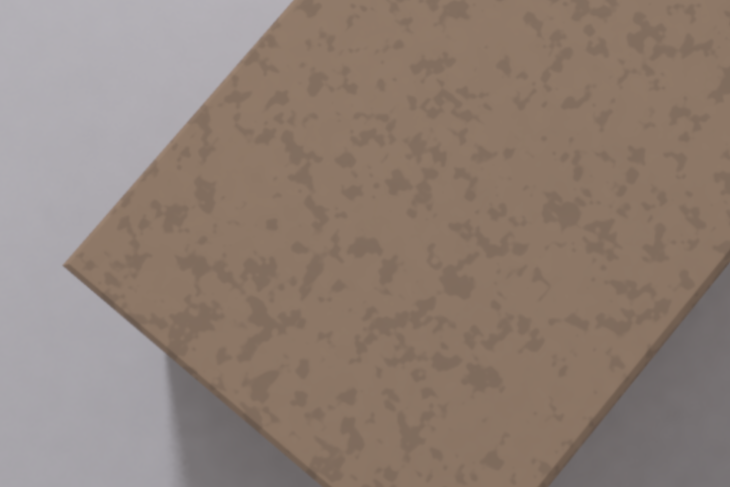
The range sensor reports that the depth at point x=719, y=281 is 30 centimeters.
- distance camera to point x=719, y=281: 30 centimeters.
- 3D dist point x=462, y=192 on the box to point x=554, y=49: 2.3 centimeters.
